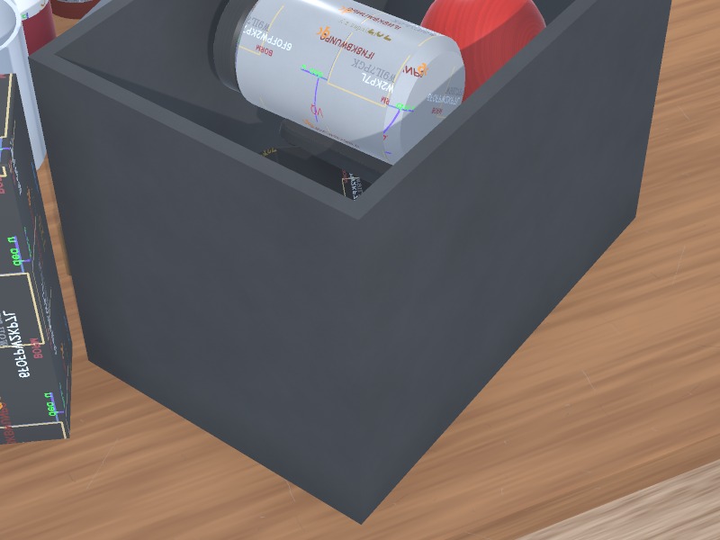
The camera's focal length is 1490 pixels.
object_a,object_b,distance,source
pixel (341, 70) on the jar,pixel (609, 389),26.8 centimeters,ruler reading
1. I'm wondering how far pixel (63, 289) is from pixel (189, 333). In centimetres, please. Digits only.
17.5
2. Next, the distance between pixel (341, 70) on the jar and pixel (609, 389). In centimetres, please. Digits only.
26.8
